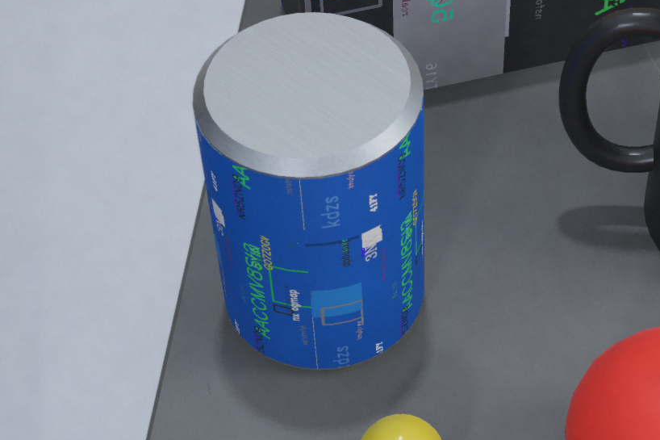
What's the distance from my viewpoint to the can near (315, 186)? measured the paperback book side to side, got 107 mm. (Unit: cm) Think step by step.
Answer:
True span ≈ 7.2 cm
Endpoints: (207, 192), (424, 190)
Span in the image = √((424 − 207)² + (192 − 190)²) = 217 px
Focal length ≈ 1580 px
Depth = focal length × true span / span in the image = 1580 × 7.2 / 217 = 52.4 cm
